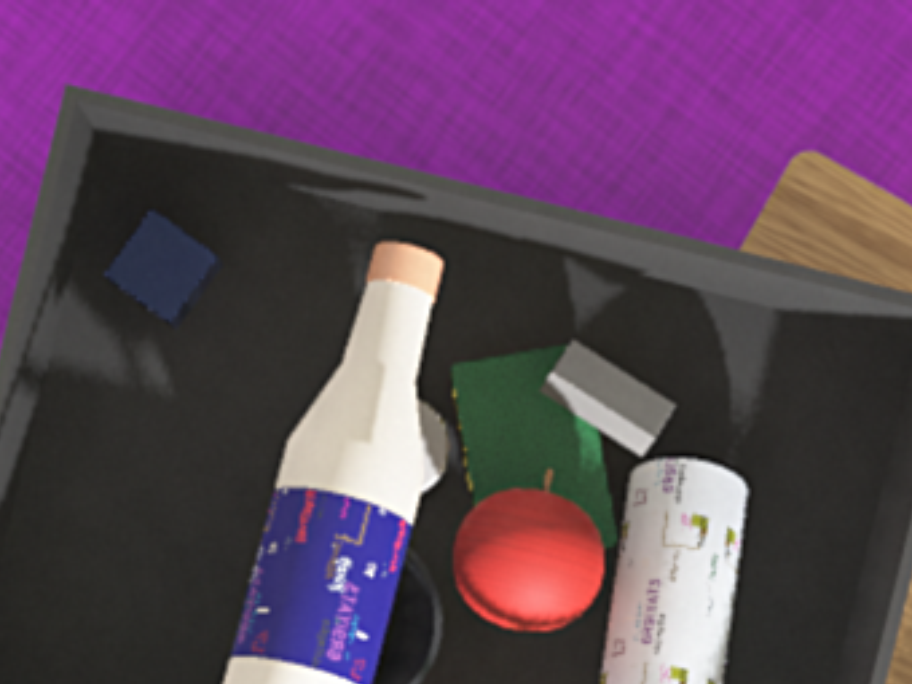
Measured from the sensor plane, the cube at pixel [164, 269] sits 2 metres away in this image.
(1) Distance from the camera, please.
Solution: The depth is 2 metres.
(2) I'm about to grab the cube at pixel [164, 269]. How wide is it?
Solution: 0.06 metres
